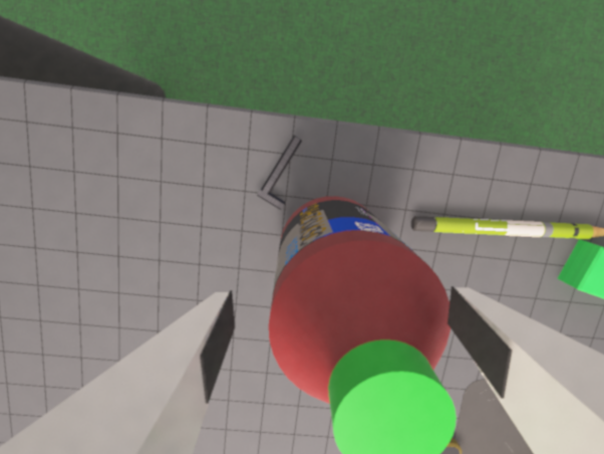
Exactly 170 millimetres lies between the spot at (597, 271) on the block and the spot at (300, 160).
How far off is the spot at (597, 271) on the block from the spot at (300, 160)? The segment joining the spot at (597, 271) on the block and the spot at (300, 160) has a length of 170 millimetres.
